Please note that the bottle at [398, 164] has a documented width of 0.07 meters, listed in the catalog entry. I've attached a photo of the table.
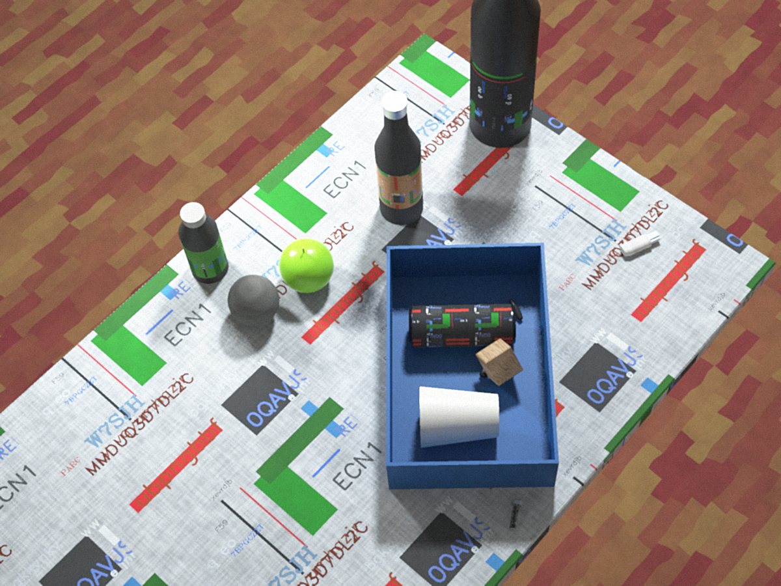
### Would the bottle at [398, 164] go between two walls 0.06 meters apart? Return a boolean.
False

